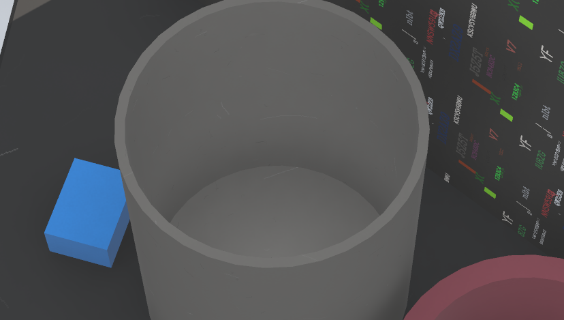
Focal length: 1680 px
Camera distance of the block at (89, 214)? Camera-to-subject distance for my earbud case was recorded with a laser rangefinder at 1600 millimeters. 573 millimeters
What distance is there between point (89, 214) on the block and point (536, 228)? 152 millimeters
